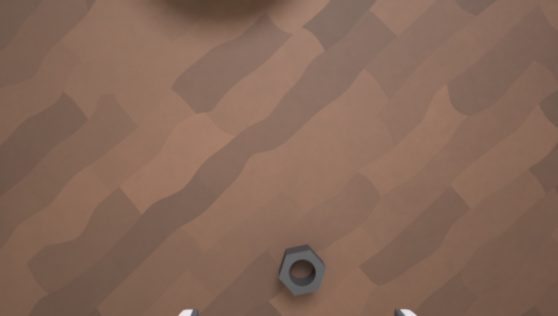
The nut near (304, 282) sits 0.16 meters from the camera.
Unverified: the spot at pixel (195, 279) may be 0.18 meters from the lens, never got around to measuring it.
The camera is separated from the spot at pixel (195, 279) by 0.17 meters.
